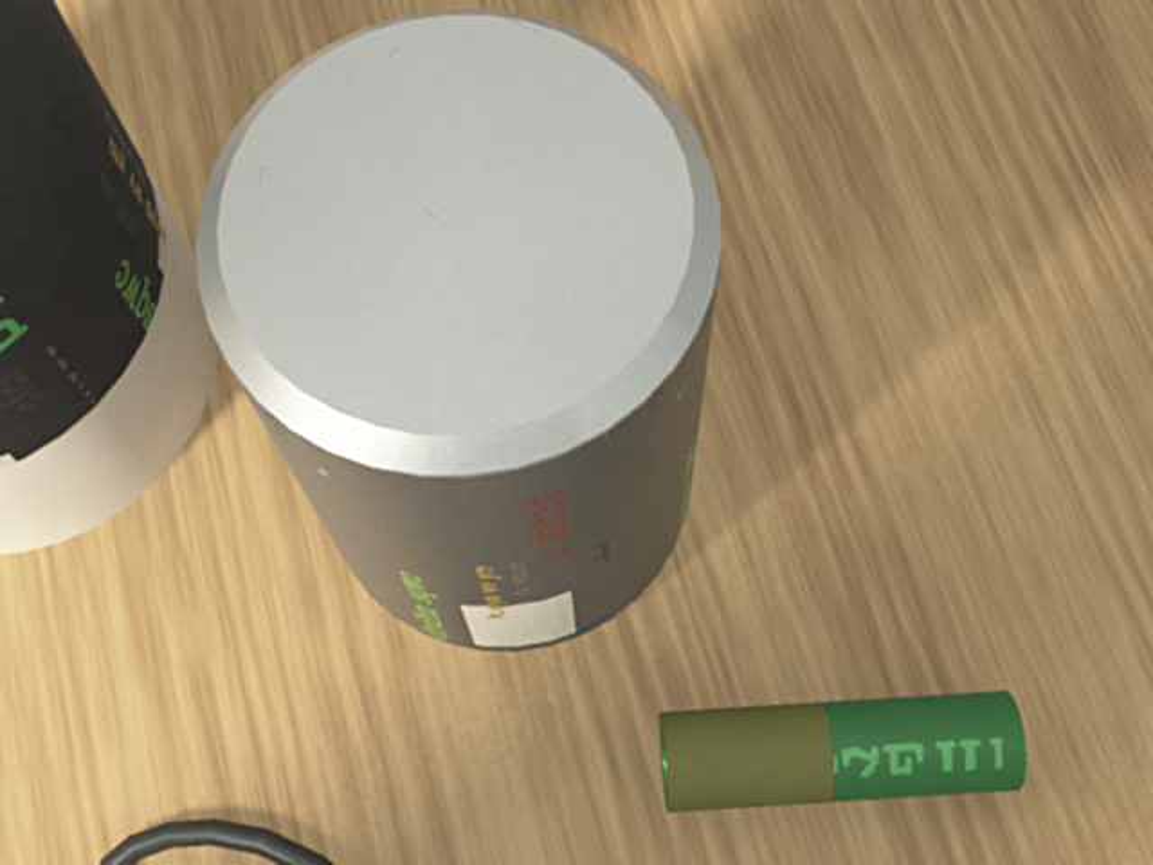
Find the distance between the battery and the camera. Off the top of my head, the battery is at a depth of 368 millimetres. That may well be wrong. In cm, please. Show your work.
Physical size: about 6.5 cm
Opposite edges: (662, 762), (1024, 739)
Size in the image = sqrt((1024 - 662)^2 + (762 - 739)^2) = 363 px
Focal length: about 1530 px
Depth = focal length * physical size / size in the image = 1530 * 6.5 / 363 = 27.4 cm
